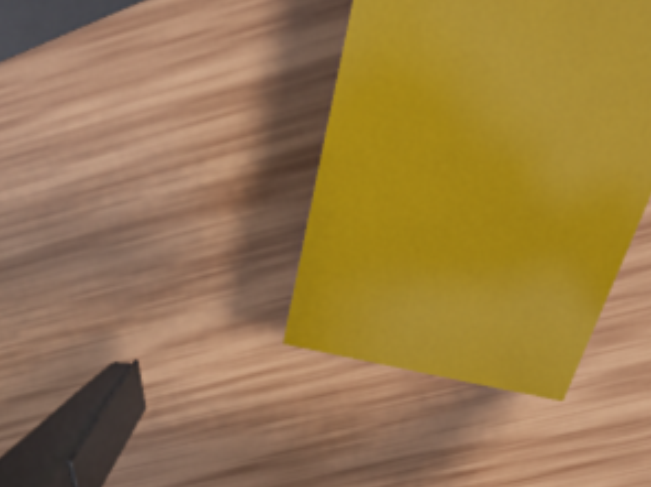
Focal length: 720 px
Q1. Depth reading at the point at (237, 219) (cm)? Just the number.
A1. 15.2

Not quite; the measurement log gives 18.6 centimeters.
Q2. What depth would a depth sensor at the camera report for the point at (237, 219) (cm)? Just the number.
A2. 18.6

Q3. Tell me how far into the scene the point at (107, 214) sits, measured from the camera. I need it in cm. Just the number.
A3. 18.9

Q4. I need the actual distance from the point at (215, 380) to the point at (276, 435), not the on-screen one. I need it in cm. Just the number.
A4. 2.6

